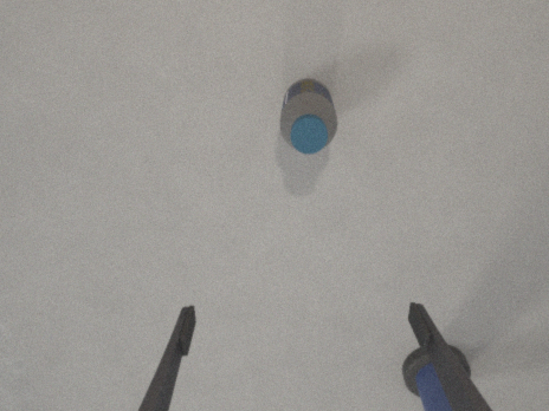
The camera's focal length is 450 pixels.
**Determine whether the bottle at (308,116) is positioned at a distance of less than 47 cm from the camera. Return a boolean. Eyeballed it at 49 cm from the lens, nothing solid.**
true

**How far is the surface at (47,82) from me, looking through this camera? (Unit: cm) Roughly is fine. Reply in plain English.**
The camera is 48 cm from the surface at (47,82).

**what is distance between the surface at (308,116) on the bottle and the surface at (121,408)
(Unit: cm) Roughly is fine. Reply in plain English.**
roughly 57 cm

